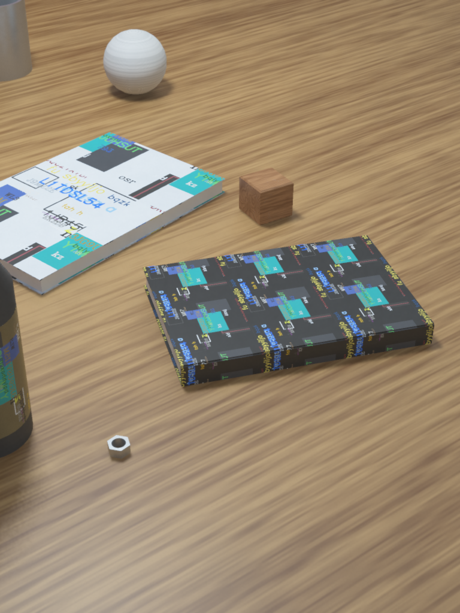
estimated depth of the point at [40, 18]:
1267 millimetres.
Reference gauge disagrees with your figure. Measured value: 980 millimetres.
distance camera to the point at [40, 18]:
980 millimetres.
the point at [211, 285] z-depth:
575 millimetres.
